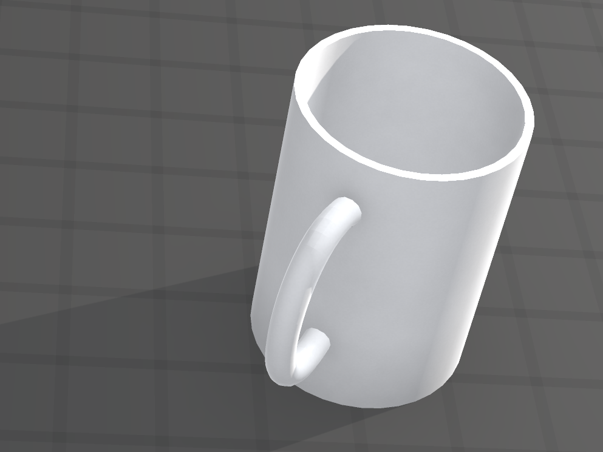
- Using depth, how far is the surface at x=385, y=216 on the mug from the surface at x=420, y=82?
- 75 mm
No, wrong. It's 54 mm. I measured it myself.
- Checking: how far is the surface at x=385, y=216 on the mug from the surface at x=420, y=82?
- 54 mm
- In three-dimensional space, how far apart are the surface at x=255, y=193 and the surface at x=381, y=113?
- 61 mm
